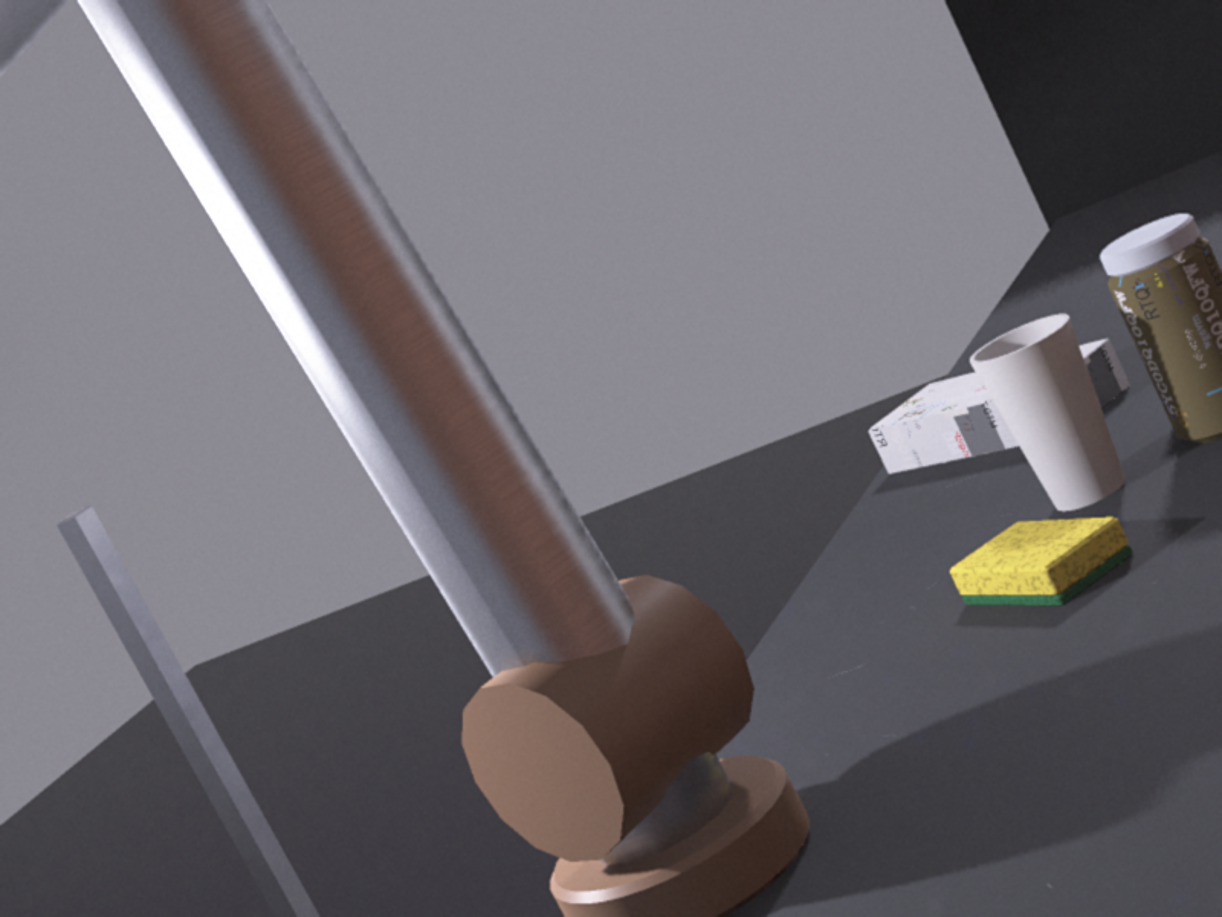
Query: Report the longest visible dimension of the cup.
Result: 0.12m.
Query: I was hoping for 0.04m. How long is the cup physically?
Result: 0.12m.
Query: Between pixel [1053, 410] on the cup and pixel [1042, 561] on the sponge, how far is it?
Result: 0.16m.
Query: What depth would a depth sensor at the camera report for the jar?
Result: 1.34m.
